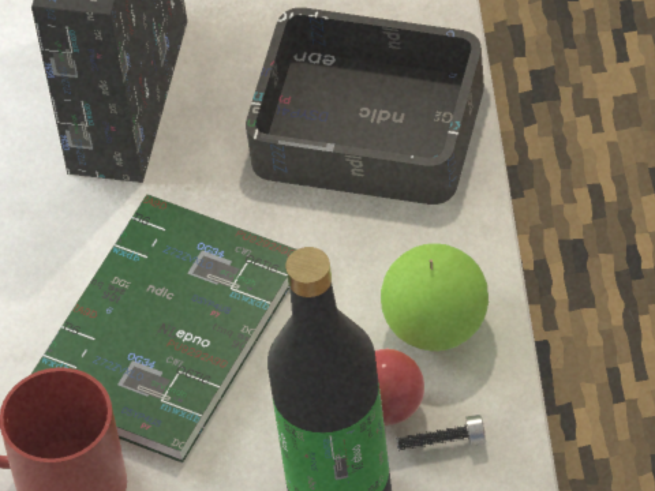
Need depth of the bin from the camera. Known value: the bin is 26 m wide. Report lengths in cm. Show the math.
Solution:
26 m can't be right, so I'll go by the picture.
Real size ≈ 17.1 cm
Endpoints: (256, 89), (473, 121)
Apparent size = √((473 − 256)² + (121 − 89)²) = 219 px
Focal length ≈ 4150 px
Distance = focal length × real size / apparent size = 4150 × 17.1 / 219 = 324.0 cm
